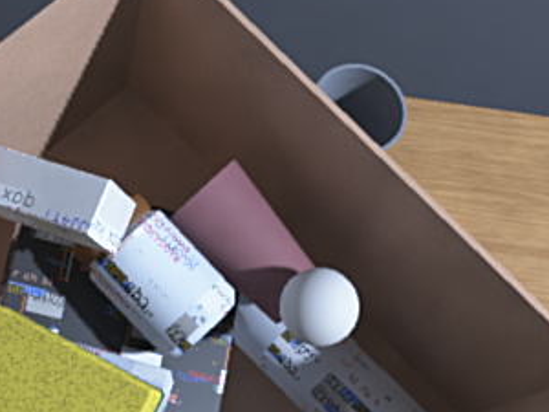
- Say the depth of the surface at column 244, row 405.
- 78.6 cm.
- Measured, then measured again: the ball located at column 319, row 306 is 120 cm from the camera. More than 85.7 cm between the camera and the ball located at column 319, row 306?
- Yep.
